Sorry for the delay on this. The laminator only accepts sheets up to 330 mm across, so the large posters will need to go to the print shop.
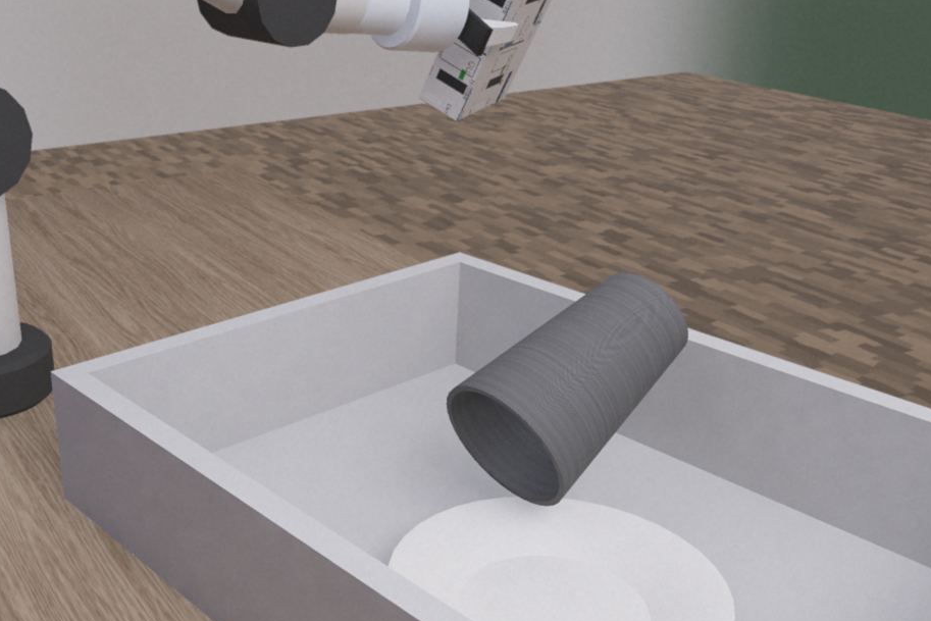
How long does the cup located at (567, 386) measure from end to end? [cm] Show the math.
Depth ~ 57.9 cm
Endpoints: (485, 470), (642, 276)
Size in the image = sqrt((642 - 485)**2 + (470 - 276)**2) = 250 px
Focal length ~ 1150 px
True size = depth * size in the image / focal length = 57.9 * 250 / 1150 = 12.6 cm
